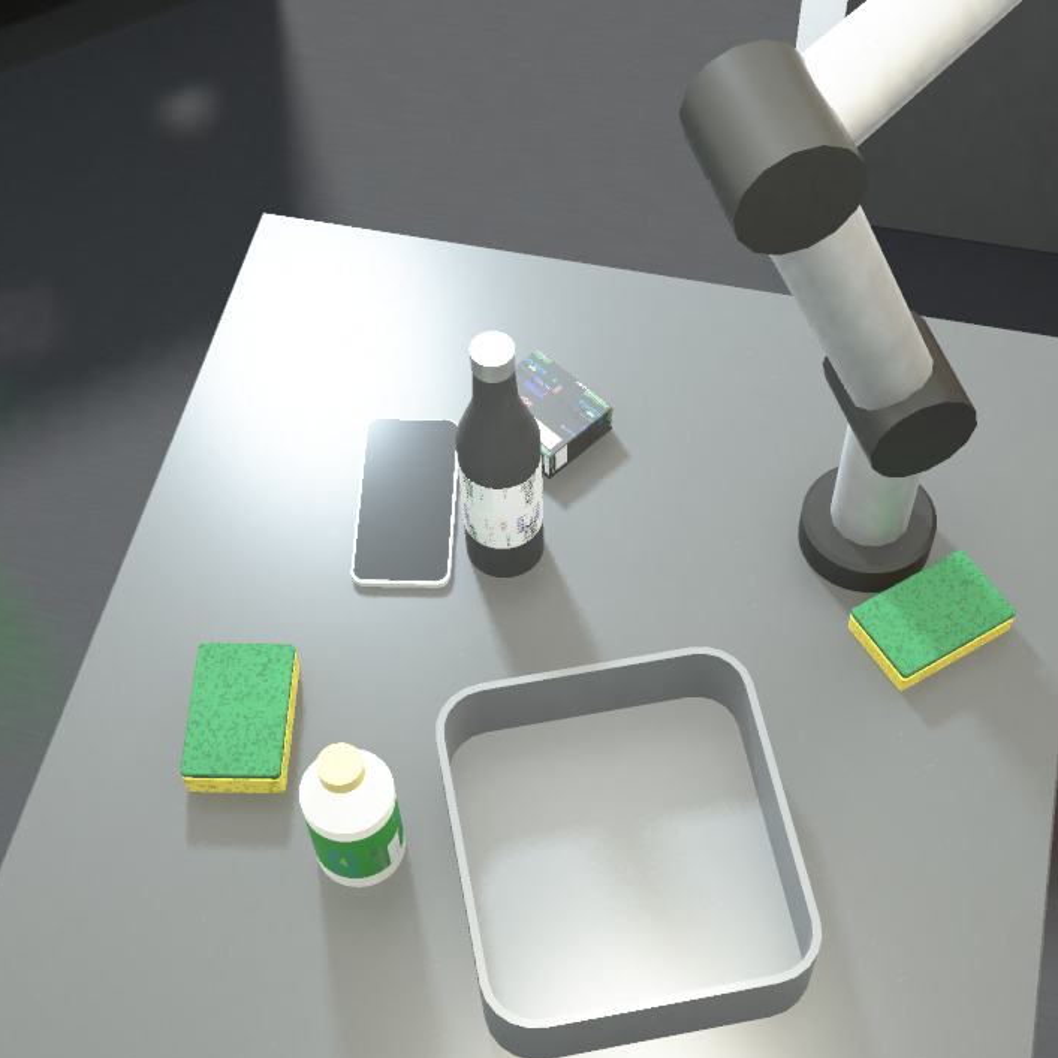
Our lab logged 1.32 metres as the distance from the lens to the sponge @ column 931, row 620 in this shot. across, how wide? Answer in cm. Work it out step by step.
Distance = 132.0 cm (from the question)
Endpoints: (908, 578), (954, 659)
Span in pixels = √((954 - 908)² + (659 - 578)²) = 93 px
Focal length ≈ 1800 px
Physical span = distance × span in pixels / focal length = 132.0 × 93 / 1800 = 6.8 cm
